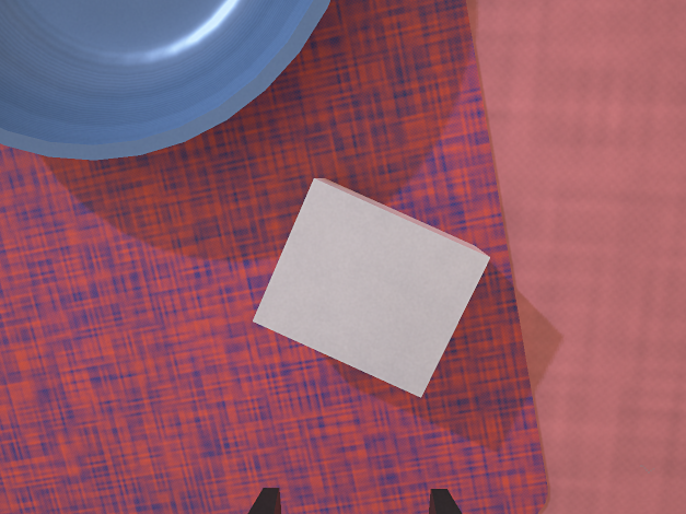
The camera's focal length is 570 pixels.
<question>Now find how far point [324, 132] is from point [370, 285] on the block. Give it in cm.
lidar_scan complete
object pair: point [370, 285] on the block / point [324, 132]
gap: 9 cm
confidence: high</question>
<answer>9 centimetres</answer>
